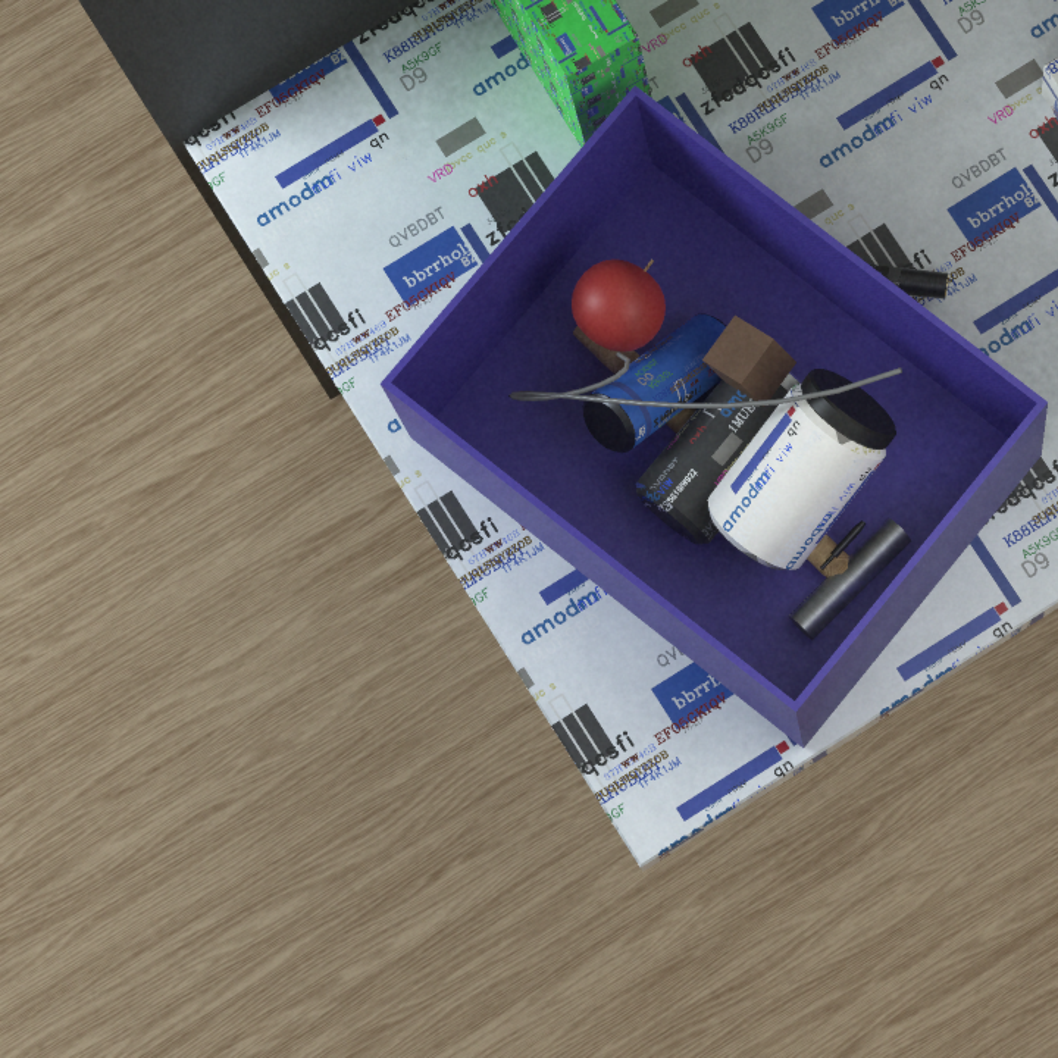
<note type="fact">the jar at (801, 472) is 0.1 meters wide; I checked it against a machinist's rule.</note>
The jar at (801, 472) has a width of 0.1 meters.
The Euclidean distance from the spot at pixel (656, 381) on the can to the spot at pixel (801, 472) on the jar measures 0.18 meters.
